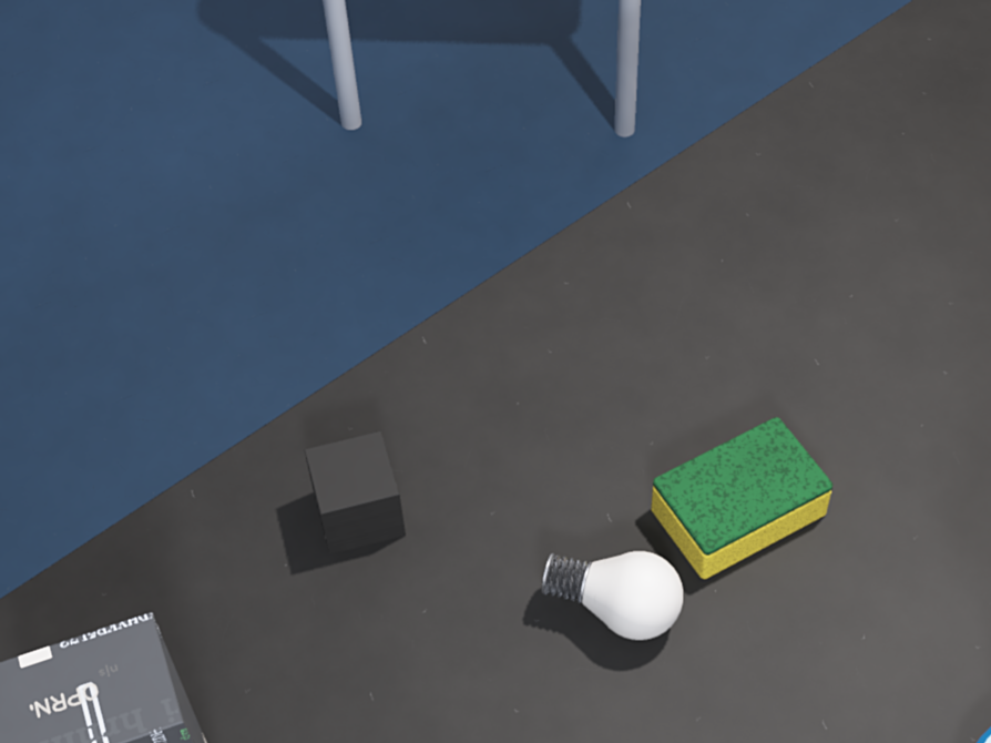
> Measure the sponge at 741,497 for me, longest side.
10.1 cm
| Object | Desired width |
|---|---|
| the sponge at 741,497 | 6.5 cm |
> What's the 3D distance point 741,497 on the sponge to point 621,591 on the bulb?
10.6 cm
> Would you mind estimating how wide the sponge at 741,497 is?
6.9 cm
